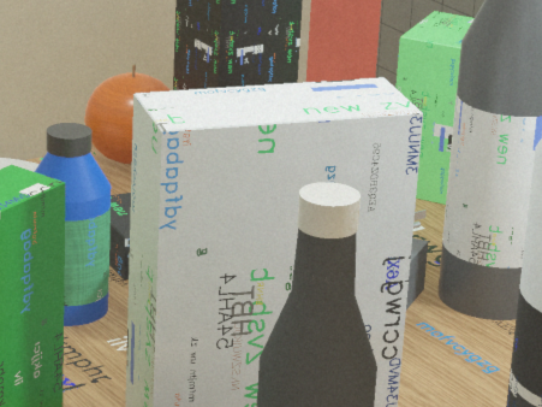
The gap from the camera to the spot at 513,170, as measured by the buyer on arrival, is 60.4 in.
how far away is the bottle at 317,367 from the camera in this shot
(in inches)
44.4 in
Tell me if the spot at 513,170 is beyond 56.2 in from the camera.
yes
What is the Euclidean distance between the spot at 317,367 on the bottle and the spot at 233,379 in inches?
9.1 in
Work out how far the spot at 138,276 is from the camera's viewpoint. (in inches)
53.1 in
